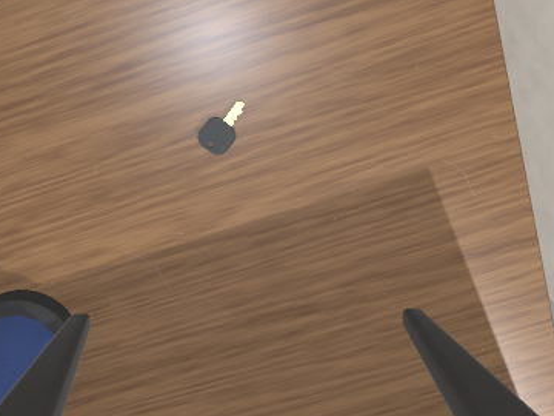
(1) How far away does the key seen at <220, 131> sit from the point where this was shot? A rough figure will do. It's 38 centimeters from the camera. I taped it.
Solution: 38 centimeters.
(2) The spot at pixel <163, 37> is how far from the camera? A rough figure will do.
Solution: Roughly 36 centimeters.
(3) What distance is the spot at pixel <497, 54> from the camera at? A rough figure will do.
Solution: Roughly 39 centimeters.
